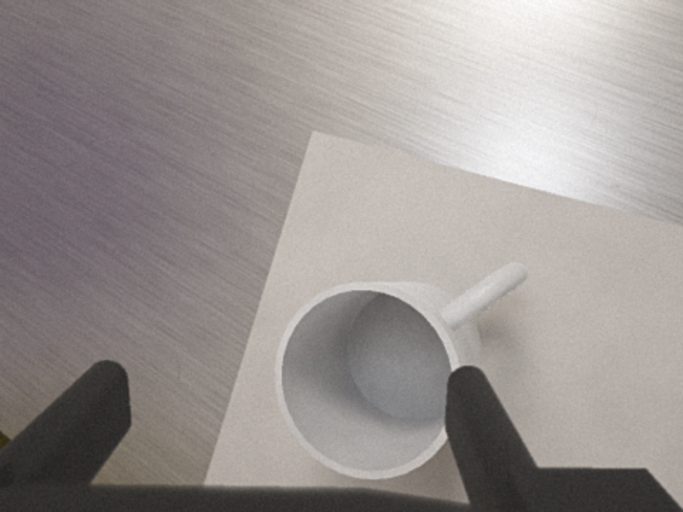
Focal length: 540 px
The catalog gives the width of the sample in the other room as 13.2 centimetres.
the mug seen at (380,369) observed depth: 29.1 centimetres
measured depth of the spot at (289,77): 32.3 centimetres
